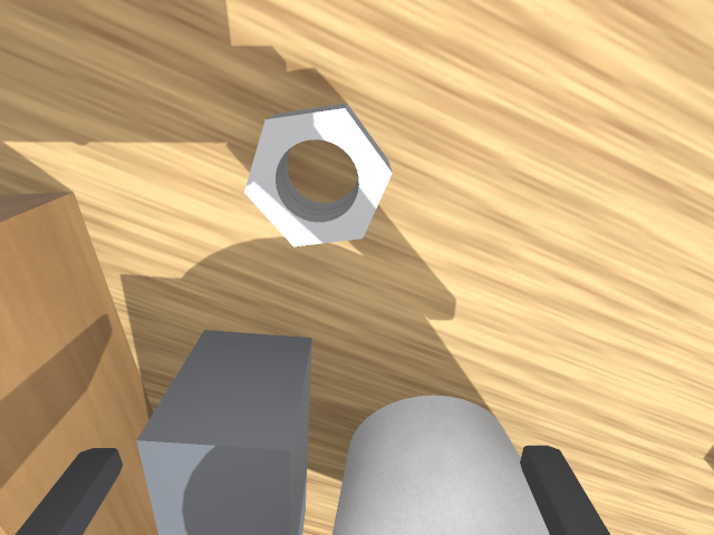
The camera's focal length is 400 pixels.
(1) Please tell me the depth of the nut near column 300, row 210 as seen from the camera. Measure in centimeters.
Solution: approx. 8.5 cm
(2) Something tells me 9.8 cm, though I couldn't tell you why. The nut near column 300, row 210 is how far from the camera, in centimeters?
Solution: approx. 8.5 cm
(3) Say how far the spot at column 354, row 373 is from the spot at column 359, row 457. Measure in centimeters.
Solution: approx. 2.3 cm
